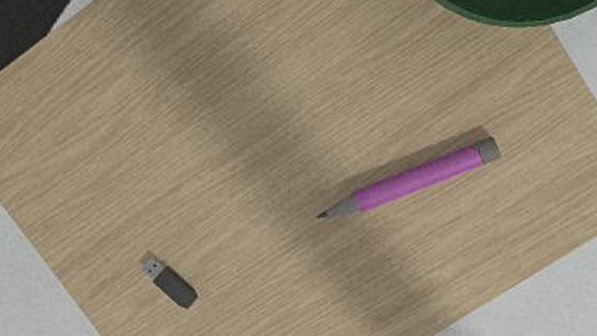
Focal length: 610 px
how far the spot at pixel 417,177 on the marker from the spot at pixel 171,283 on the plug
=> about 186 mm
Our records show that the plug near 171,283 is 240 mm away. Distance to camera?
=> 240 mm
